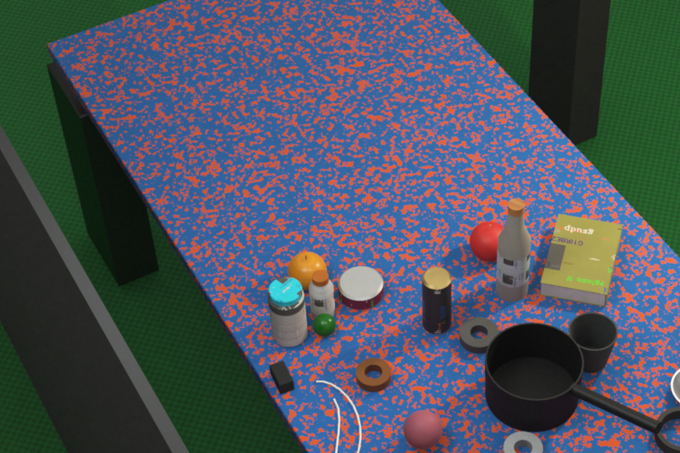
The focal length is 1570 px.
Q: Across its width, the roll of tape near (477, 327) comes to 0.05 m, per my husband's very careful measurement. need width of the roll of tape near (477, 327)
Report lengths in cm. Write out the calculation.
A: Physical span ≈ 5.0 cm (your figure)
No estimate is needed, so the answer is 5.0 cm.
